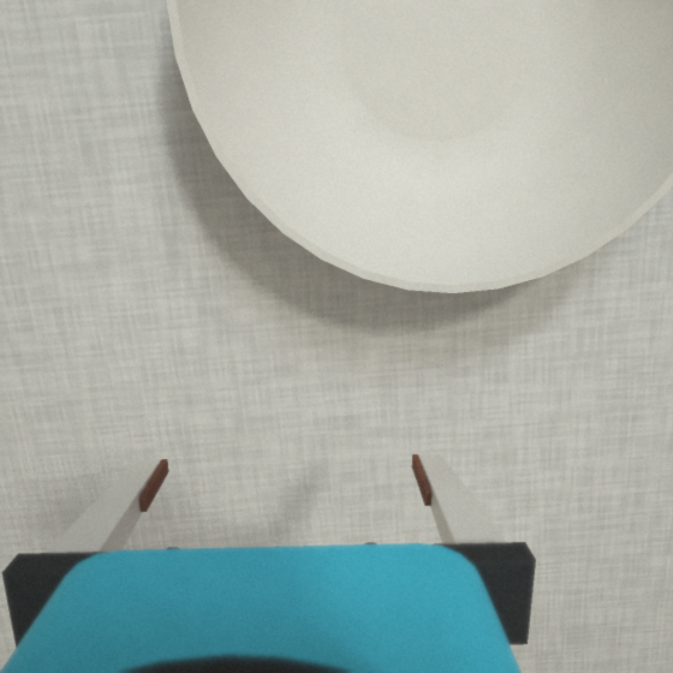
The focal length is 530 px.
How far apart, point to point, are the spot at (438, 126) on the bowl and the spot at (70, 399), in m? 0.2 m
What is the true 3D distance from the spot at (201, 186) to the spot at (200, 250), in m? 0.026 m
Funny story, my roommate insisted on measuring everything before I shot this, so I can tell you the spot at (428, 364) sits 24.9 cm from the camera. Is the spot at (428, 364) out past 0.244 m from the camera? Yep
